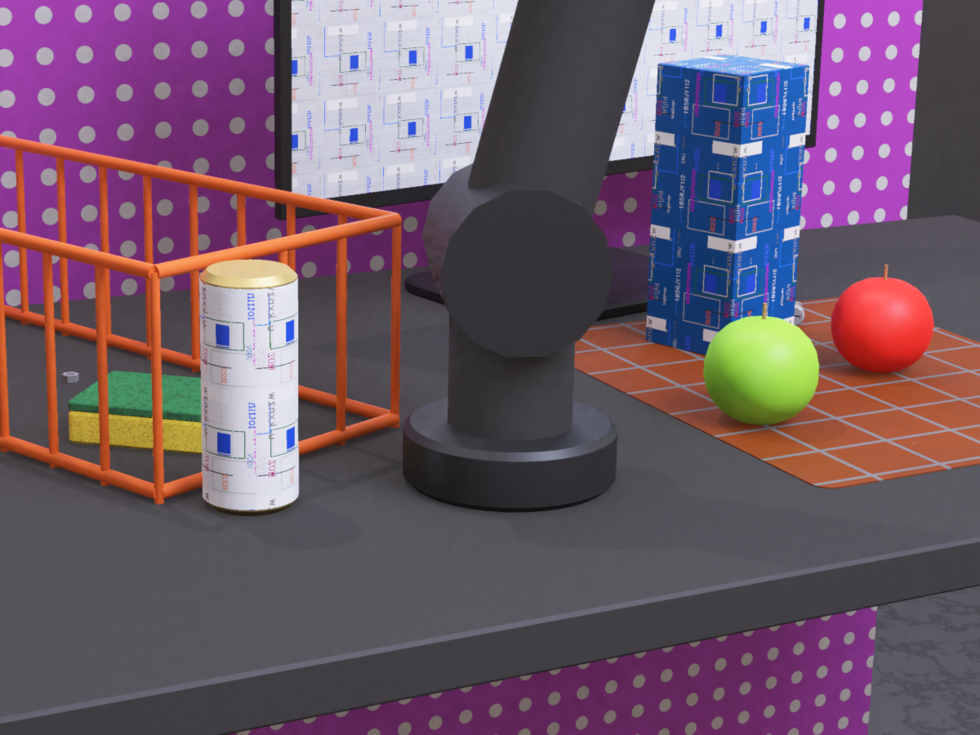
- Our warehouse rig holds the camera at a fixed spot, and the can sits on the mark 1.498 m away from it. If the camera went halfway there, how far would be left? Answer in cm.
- 74.9 cm
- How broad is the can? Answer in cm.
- 6.7 cm
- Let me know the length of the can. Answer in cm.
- 18 cm
